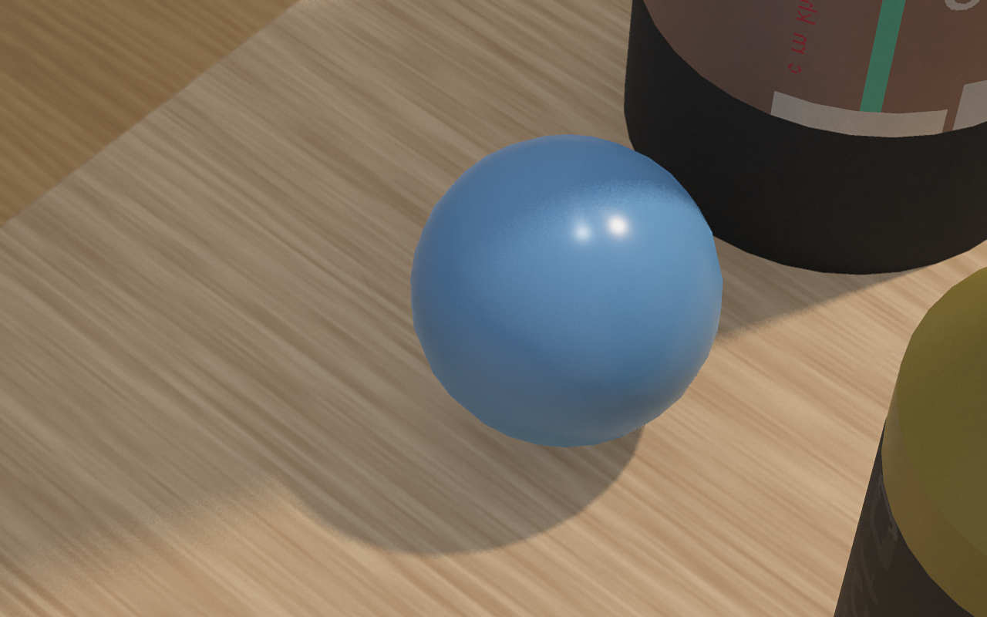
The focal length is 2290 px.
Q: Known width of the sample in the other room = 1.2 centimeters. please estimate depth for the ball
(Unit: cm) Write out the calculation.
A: Physical span ≈ 5.4 cm
Opposite edges: (414, 326), (716, 256)
Span in the image = √((716 − 414)² + (326 − 256)²) = 310 px
Depth = focal length × physical span ÷ span in the image = 2290 × 5.4 ÷ 310 = 39.9 cm
